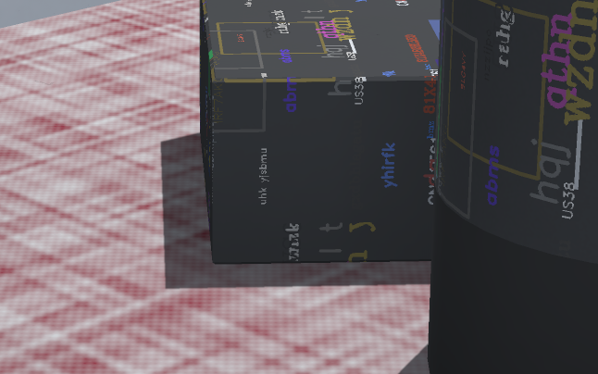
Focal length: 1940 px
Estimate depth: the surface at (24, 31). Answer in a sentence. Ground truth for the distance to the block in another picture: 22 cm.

The depth is 64 cm.

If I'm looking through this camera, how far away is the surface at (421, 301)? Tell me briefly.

43 cm.

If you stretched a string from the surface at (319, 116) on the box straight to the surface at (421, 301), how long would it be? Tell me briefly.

Around 5 cm.

